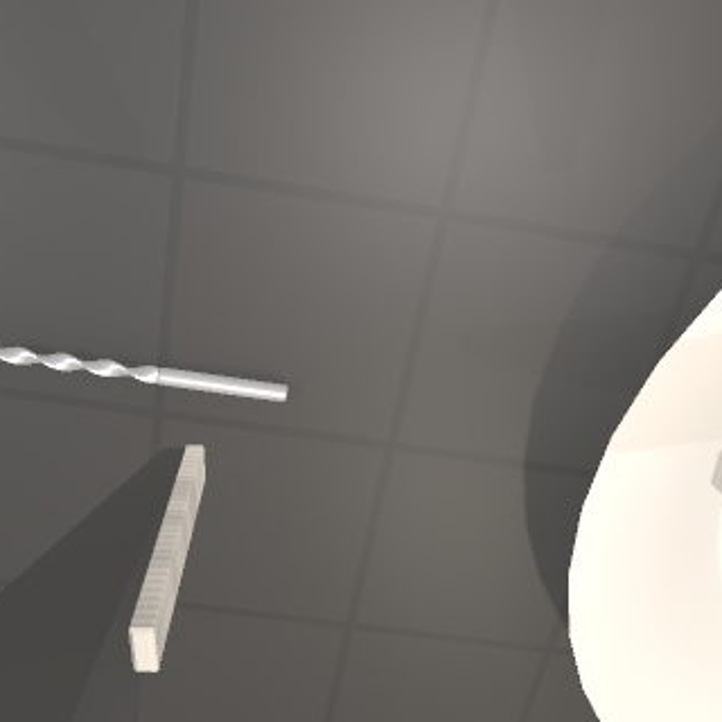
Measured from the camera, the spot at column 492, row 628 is 174 mm away.
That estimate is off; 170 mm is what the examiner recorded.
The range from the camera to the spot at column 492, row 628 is 170 mm.
